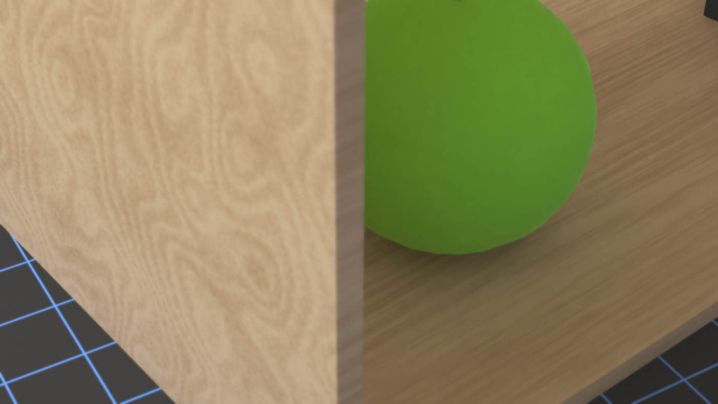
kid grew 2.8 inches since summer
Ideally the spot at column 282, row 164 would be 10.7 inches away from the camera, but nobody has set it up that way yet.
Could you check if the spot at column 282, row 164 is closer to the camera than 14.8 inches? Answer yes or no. Yes
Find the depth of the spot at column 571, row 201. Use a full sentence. Seen from the camera, the spot at column 571, row 201 lies at a depth of 15.9 inches.
